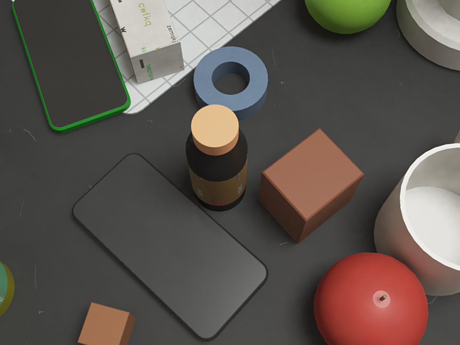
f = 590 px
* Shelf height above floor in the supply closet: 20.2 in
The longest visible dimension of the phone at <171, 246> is 5.9 in.
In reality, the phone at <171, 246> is 2.9 in wide.
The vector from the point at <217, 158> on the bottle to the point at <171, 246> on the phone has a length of 3.9 in.
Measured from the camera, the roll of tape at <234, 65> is 19.8 in away.
